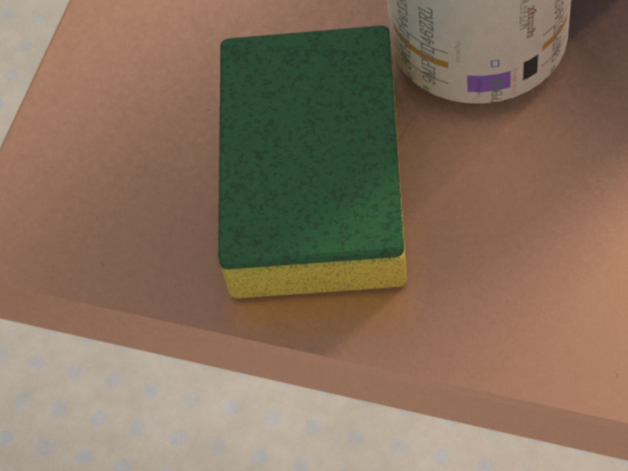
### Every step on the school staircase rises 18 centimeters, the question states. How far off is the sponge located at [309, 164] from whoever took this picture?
52 centimeters

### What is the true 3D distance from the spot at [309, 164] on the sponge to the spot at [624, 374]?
14 centimeters

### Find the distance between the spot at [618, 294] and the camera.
52 centimeters

